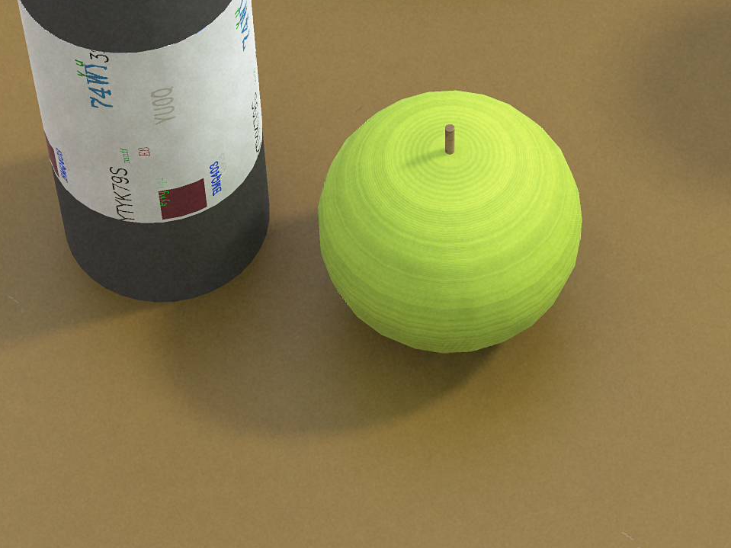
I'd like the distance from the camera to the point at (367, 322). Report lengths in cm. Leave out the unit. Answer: 75
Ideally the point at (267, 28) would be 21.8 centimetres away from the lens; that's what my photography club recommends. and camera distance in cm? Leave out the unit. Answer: 83.6
